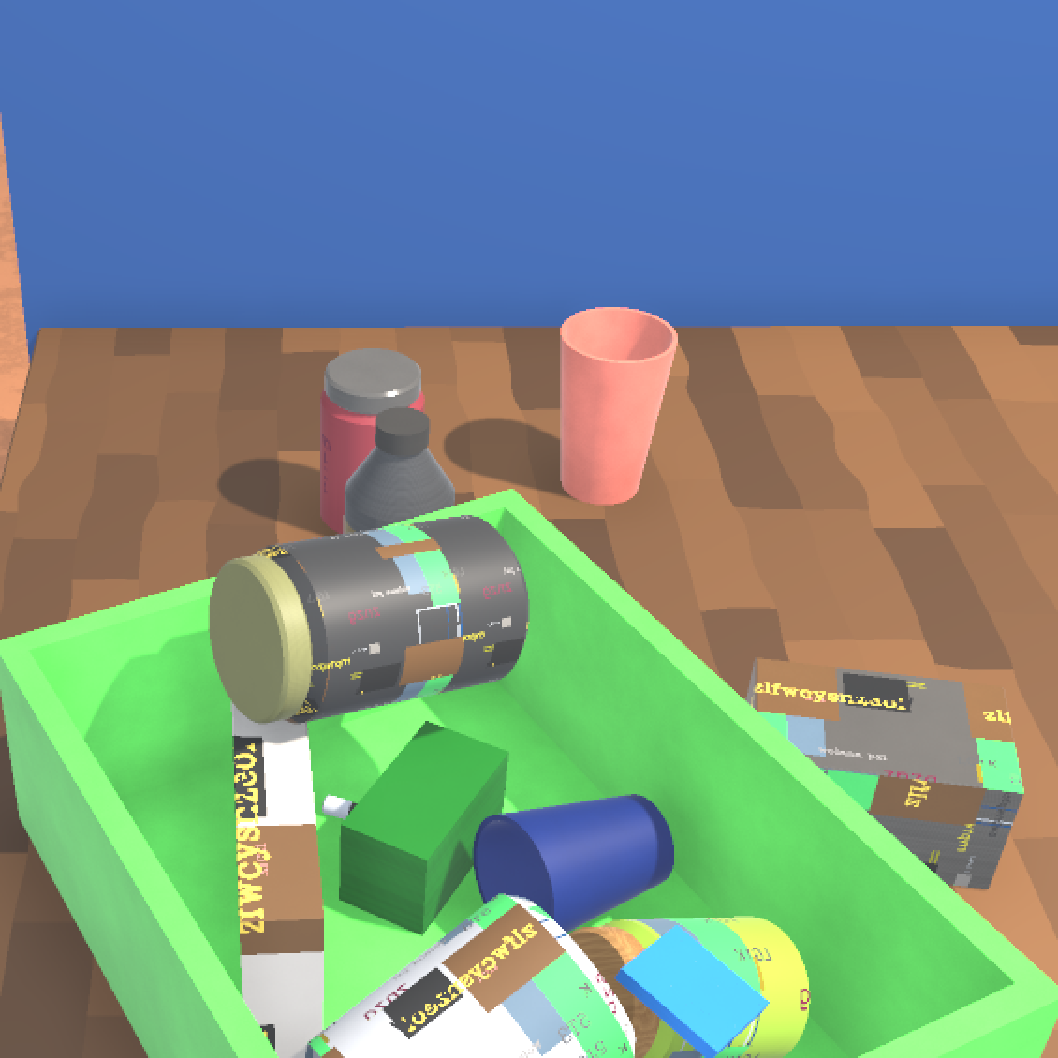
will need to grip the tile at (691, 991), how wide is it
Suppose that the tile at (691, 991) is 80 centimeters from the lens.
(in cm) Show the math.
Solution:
Depth = 80.0 cm (given)
Edge pixels: (645, 950), (740, 1032)
Span in pixels = sqrt((740 - 645)^2 + (1032 - 950)^2) = 125 px
Focal length: about 1700 px
Physical span = depth * span in pixels / focal length = 80.0 * 125 / 1700 = 5.9 cm
